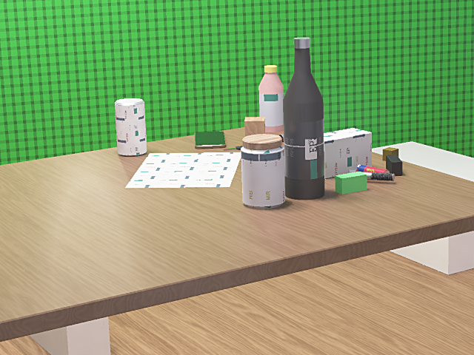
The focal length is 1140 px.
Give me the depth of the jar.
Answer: approx. 2.07 m
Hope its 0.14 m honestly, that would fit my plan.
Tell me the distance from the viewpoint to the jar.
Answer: approx. 2.07 m
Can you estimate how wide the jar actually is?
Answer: approx. 0.08 m
